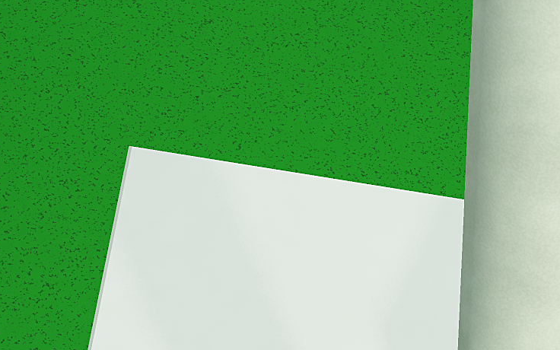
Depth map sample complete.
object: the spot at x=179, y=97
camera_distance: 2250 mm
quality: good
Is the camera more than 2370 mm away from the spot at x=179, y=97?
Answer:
Nope.
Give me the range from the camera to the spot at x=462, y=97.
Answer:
That's 2314 mm.
